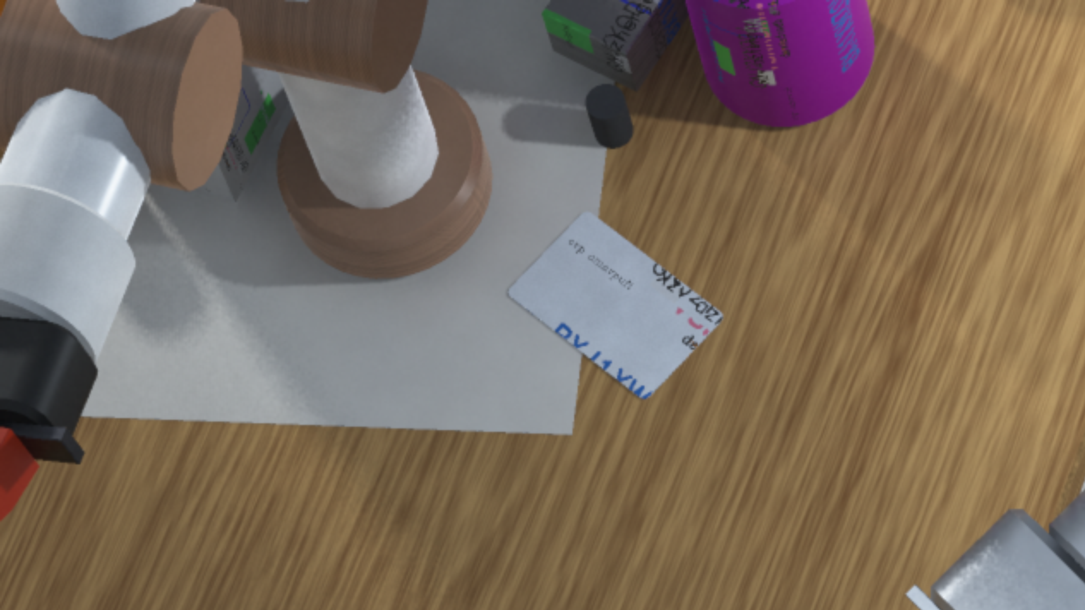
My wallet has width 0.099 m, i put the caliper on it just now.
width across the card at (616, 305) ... 0.05 m
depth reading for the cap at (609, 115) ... 2.5 m
